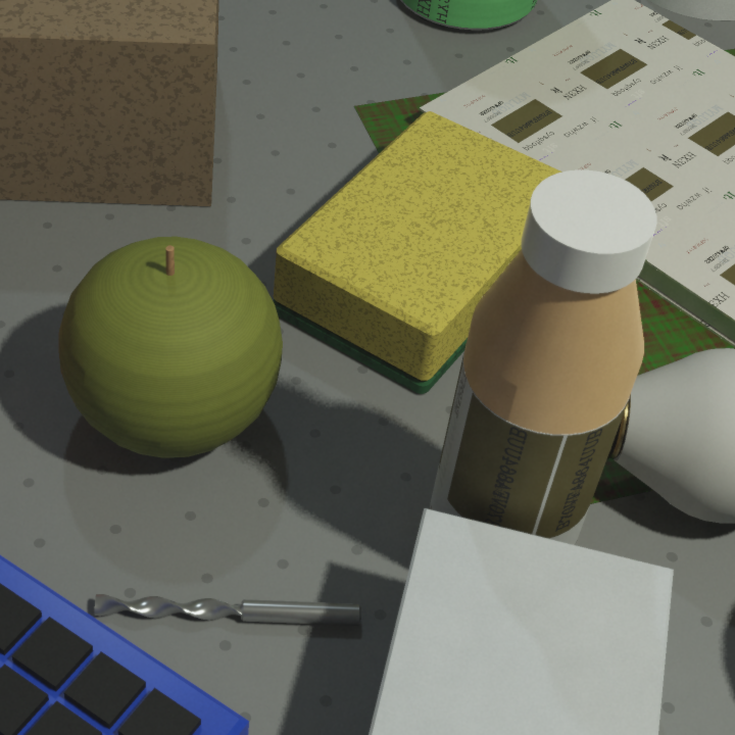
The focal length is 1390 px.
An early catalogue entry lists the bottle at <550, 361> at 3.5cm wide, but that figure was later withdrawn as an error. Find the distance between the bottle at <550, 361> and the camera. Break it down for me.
Physical size: about 4.4 cm
Opposite edges: (470, 329), (638, 371)
Size in pixels = sqrt((638 - 470)^2 + (371 - 329)^2) = 173 px
Distance from the camera = focal length * physical size / size in pixels = 1390 * 4.4 / 173 = 35.4 cm
